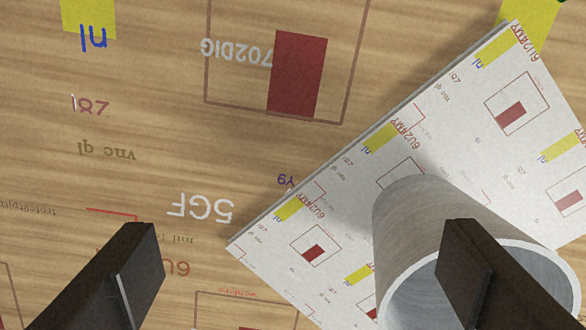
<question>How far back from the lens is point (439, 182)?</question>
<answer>That's 190 mm.</answer>
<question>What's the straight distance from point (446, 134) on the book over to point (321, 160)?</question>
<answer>About 78 mm apart.</answer>
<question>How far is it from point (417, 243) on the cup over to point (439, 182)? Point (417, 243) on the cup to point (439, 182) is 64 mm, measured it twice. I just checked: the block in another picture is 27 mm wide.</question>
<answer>The stated value is 64 mm.</answer>
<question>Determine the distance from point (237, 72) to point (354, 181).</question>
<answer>I get 101 mm.</answer>
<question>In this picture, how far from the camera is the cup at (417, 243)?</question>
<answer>It's 141 mm away.</answer>
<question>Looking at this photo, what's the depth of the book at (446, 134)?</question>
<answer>The camera is 196 mm from the book at (446, 134).</answer>
